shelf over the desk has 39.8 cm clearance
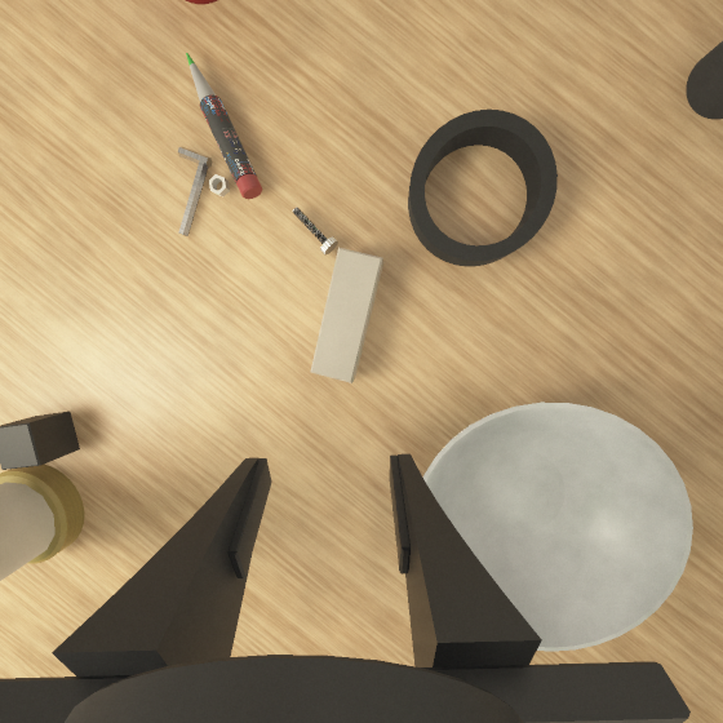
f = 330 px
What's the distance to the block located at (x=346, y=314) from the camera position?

24.3 cm

